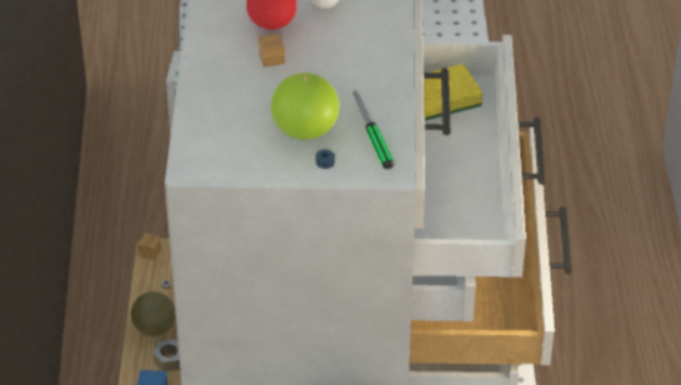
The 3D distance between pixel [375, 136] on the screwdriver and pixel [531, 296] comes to 0.4m.
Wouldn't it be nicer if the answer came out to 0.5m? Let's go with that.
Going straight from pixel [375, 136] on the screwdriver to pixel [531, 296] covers 0.4m.
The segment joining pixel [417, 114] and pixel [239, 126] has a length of 0.23m.
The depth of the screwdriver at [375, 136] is 2.37m.
